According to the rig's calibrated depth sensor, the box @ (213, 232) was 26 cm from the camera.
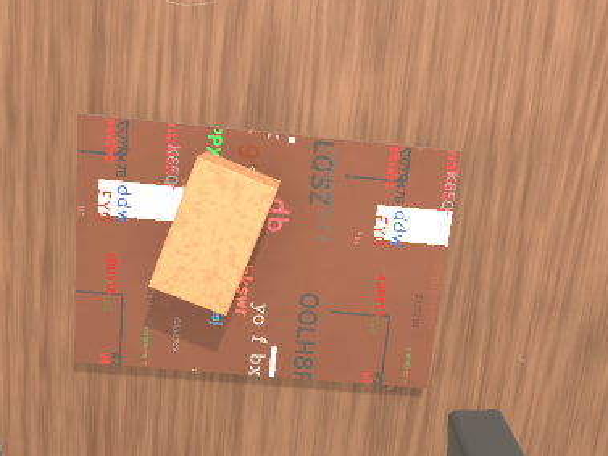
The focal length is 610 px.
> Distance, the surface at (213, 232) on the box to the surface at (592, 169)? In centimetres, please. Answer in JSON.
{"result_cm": 18.3}
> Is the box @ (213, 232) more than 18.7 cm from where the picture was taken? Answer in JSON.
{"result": true}
